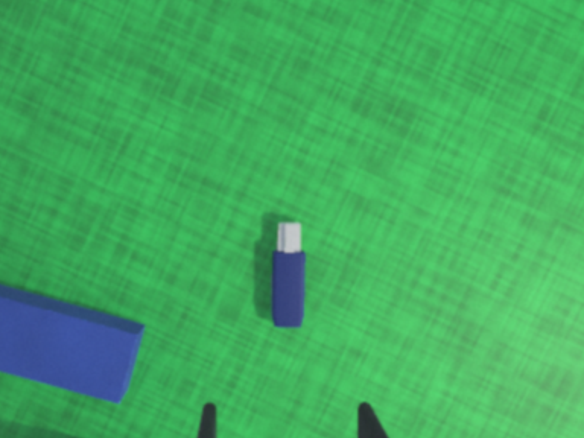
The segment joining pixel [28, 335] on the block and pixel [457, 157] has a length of 245 mm.
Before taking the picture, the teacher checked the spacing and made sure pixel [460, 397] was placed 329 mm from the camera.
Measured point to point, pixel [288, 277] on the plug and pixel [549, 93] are 174 mm apart.
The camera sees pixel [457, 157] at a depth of 320 mm.
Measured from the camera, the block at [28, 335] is 289 mm away.
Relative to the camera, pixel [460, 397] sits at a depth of 329 mm.
